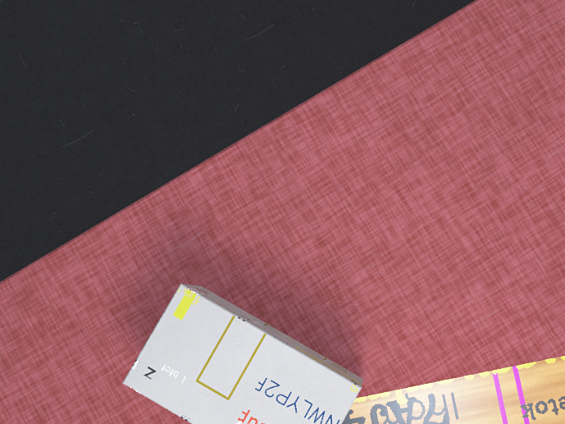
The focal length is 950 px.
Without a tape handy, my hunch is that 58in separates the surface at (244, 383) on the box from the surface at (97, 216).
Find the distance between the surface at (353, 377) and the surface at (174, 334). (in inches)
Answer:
That's roughly 4.7in.
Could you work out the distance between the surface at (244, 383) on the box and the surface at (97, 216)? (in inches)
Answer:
About 43.9in apart.
